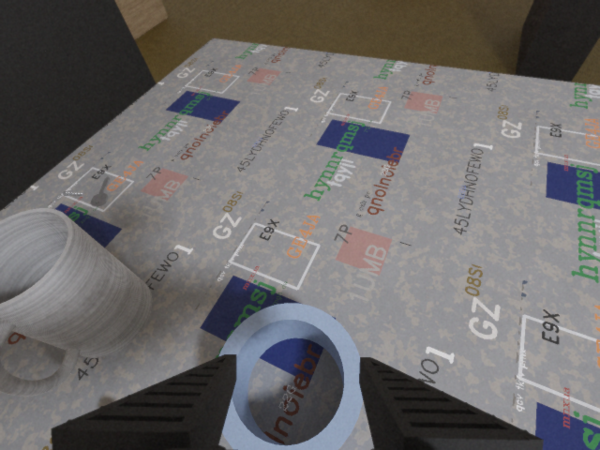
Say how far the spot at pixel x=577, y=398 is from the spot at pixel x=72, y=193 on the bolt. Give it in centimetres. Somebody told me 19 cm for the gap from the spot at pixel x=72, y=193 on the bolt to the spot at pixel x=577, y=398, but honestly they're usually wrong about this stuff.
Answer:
54.7
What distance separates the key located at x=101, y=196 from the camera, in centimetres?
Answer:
39
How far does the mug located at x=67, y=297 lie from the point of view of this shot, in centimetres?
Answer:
21
